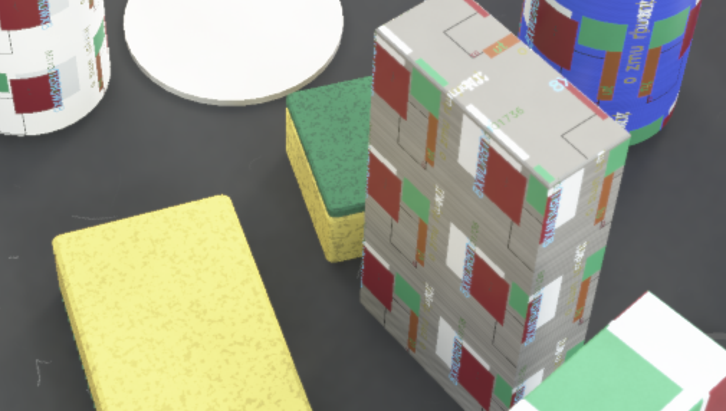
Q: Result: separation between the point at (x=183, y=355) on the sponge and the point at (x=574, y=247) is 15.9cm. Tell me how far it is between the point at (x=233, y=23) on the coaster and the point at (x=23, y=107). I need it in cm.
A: 11.6cm
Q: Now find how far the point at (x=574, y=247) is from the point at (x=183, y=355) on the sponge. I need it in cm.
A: 15.9cm
